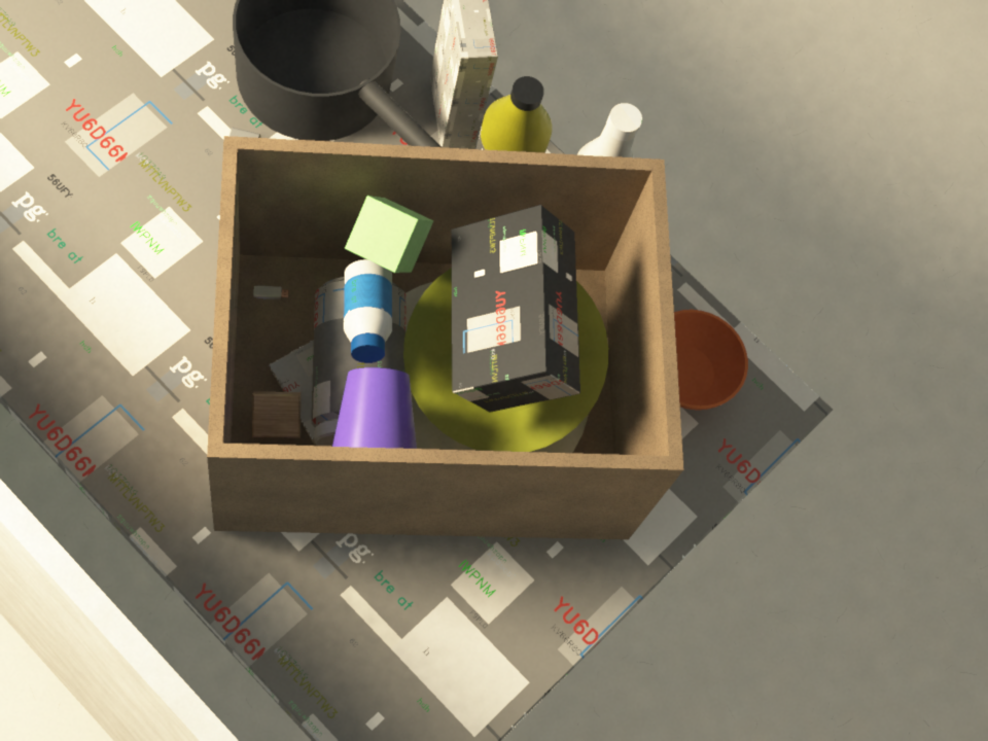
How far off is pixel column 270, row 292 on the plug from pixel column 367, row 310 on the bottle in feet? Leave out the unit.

0.7

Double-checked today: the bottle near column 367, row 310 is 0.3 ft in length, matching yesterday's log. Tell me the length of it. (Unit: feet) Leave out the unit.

0.3

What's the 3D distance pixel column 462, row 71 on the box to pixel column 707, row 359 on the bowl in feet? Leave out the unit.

1.2

